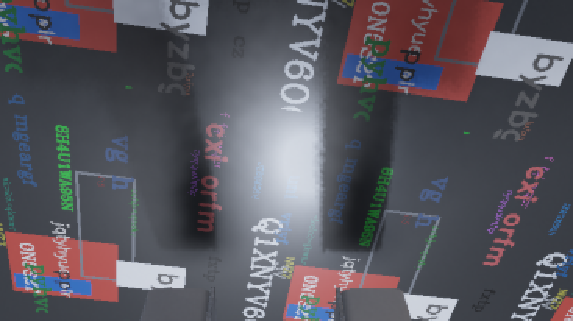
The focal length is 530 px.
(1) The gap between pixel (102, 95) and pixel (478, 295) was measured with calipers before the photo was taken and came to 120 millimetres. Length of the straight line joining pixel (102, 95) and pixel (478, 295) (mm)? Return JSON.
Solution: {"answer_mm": 120}
